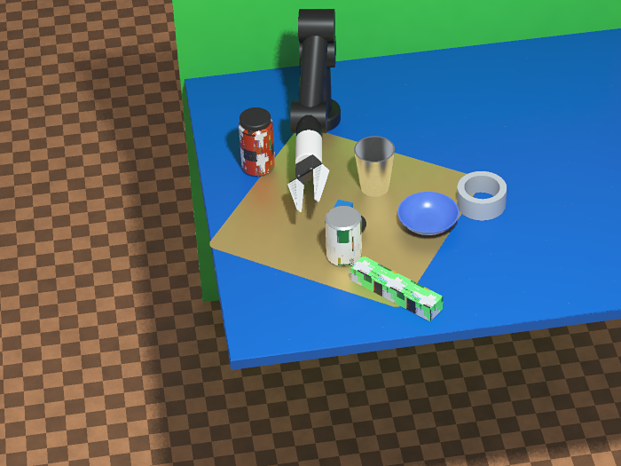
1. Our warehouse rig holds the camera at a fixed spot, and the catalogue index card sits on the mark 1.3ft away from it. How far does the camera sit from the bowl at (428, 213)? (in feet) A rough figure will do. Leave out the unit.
13
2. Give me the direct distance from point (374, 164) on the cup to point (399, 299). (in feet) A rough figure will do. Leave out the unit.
1
